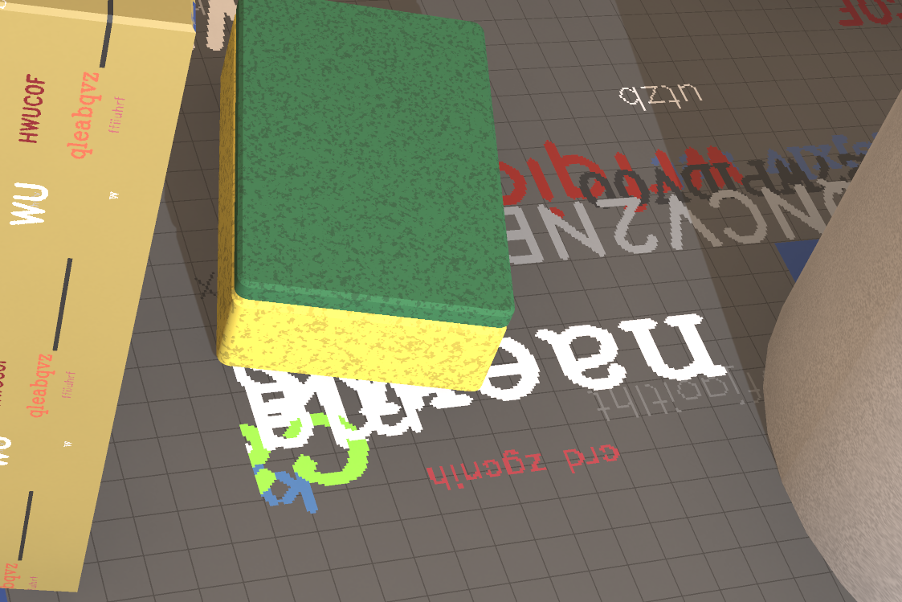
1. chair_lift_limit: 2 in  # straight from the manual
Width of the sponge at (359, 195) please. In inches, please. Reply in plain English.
In reality, the sponge at (359, 195) is 2.7 in wide.
